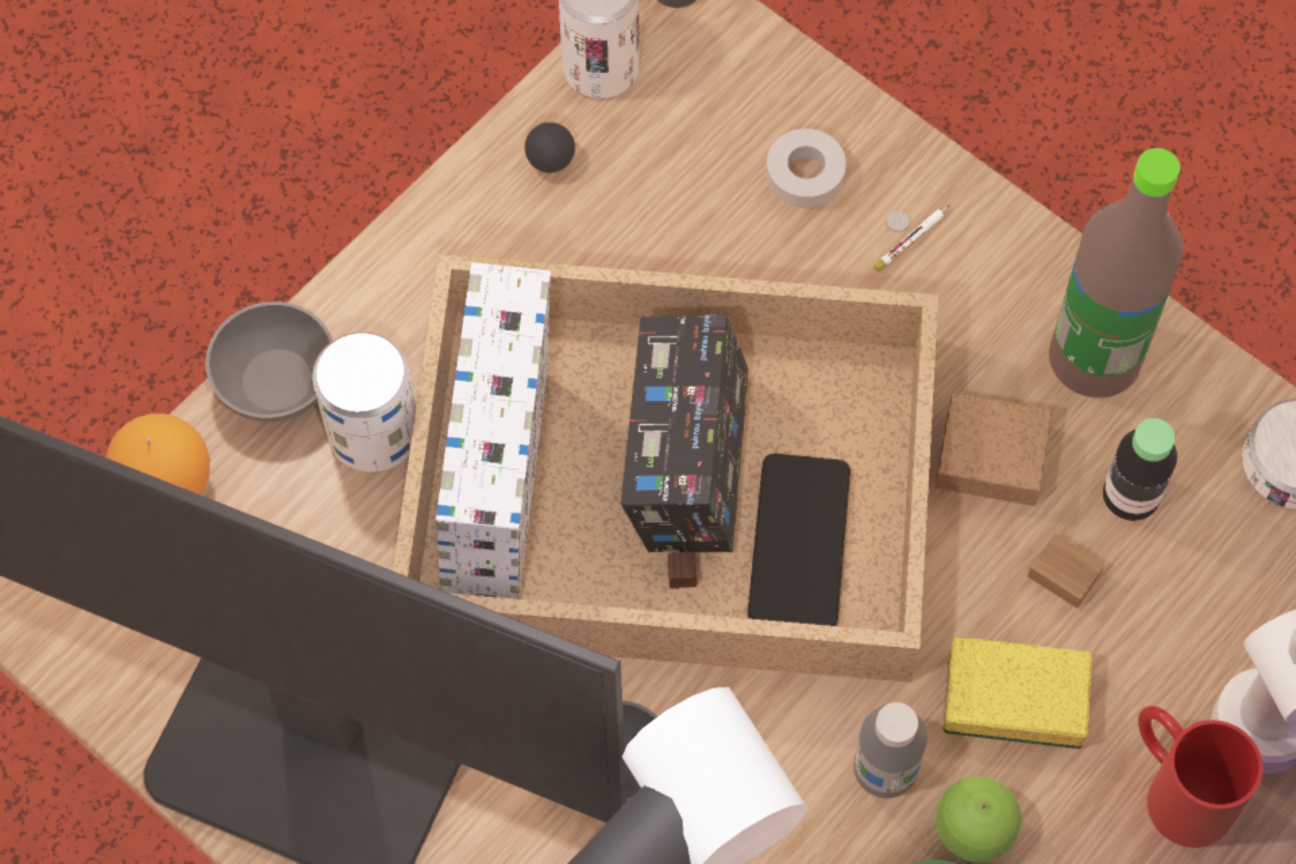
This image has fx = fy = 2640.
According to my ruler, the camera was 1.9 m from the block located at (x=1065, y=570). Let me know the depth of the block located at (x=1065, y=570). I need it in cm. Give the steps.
Depth ≈ 190.0 cm (given)
Answer: 190.0 cm
